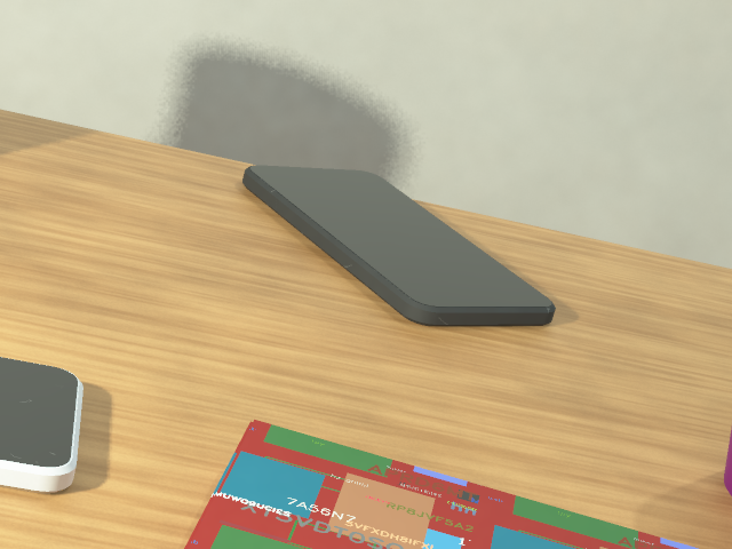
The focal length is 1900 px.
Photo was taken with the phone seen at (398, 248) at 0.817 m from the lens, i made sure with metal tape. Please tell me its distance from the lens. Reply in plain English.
0.817 m from the camera.
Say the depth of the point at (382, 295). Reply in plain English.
0.777 m.
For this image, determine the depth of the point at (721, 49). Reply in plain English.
1.23 m.
